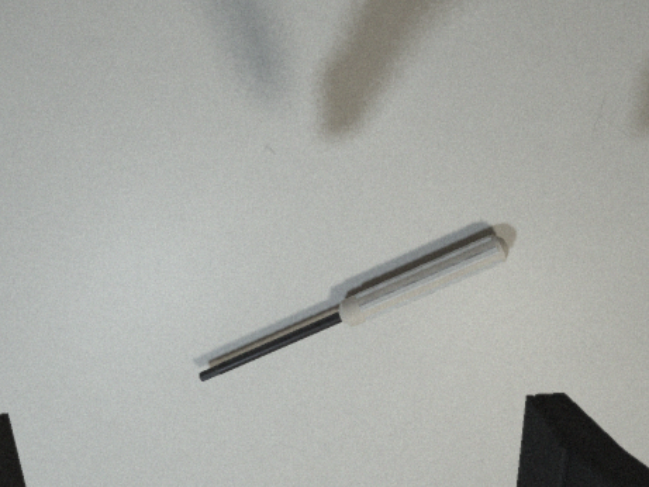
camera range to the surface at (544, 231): 0.21 meters
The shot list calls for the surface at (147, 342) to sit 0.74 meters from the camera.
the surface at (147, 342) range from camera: 0.23 meters
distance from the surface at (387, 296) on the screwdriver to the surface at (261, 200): 0.07 meters
